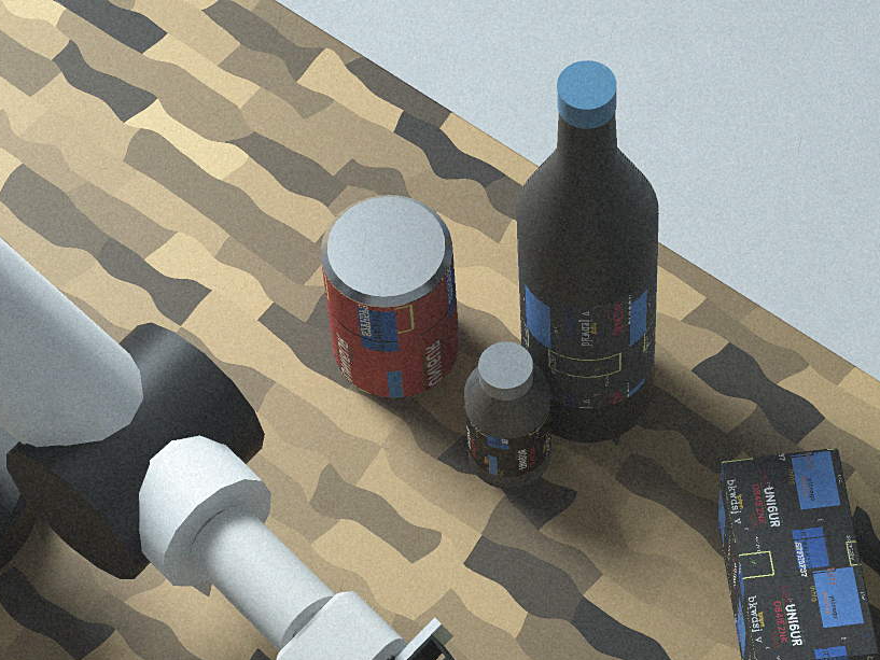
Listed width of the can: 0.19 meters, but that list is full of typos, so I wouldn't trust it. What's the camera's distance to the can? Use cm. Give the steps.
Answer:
Actual size: about 7.2 cm
Opposite edges: (326, 301), (455, 292)
Size in pixels = sqrt((455 - 326)^2 + (301 - 292)^2) = 129 px
Focal length: about 3200 px
Distance = focal length * actual size / size in pixels = 3200 * 7.2 / 129 = 178.6 cm
